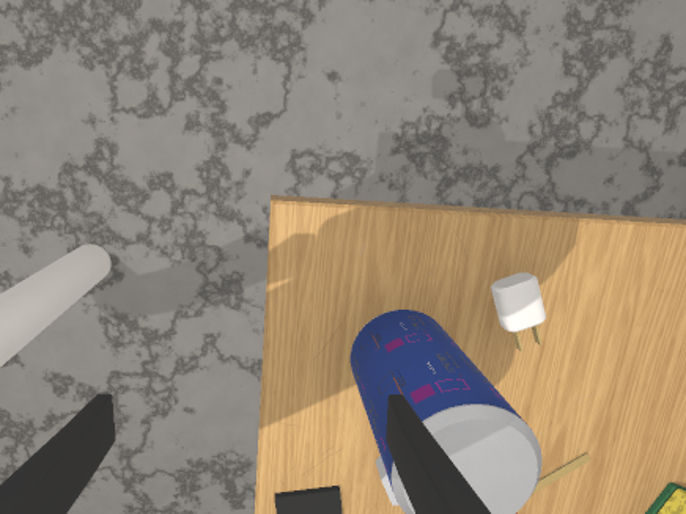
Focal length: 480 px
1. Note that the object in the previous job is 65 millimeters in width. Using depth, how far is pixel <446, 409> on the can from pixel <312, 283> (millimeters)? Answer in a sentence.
I get 127 millimeters.
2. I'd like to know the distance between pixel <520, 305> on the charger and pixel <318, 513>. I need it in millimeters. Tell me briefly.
Straight line: 203 millimeters.
